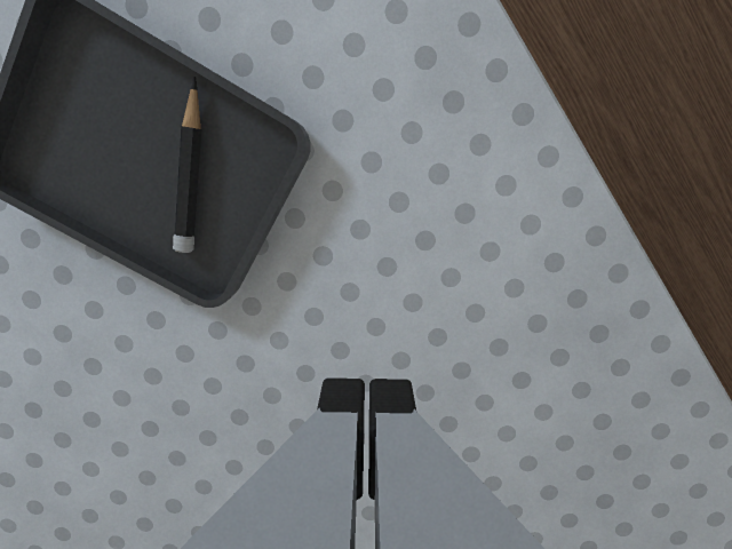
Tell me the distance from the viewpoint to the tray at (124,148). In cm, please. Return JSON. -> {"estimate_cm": 22.9}
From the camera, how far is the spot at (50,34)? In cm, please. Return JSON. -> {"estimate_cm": 21.7}
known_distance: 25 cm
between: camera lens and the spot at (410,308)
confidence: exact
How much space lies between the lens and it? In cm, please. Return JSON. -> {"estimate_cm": 25}
